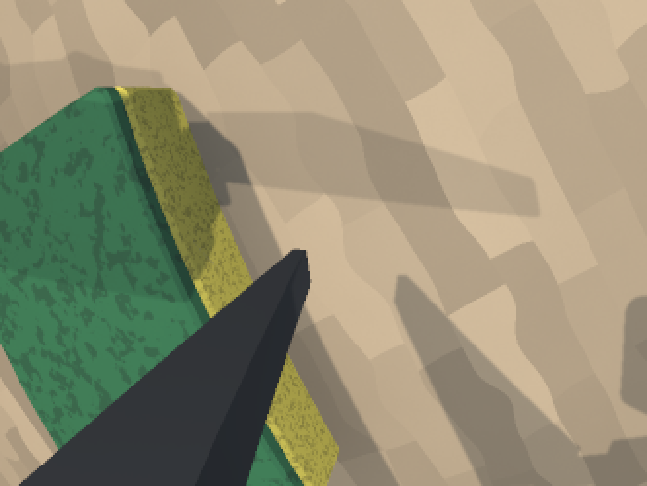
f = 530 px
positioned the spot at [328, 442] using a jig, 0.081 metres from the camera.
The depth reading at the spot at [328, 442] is 0.081 metres.
